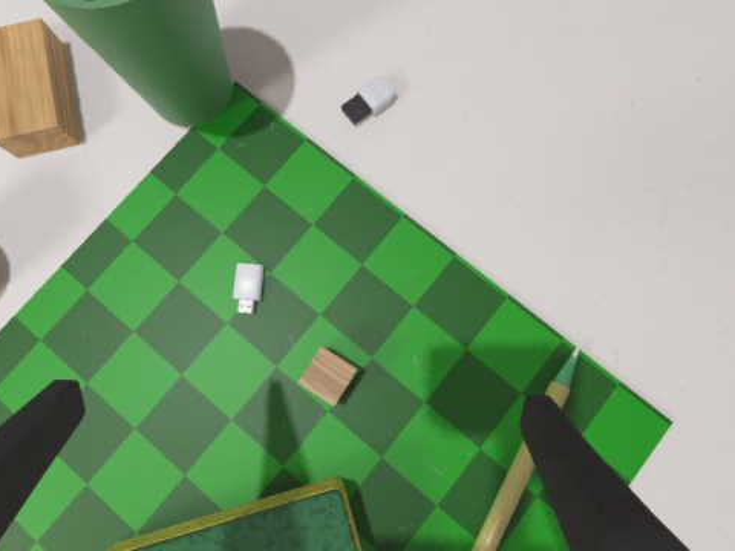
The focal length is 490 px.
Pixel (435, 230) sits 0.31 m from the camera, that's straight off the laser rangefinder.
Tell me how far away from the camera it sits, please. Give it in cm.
31 cm
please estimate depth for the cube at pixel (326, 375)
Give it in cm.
26.6 cm
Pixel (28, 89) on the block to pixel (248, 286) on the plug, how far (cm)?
18.2 cm
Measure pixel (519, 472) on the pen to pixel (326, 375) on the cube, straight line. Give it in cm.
11.7 cm
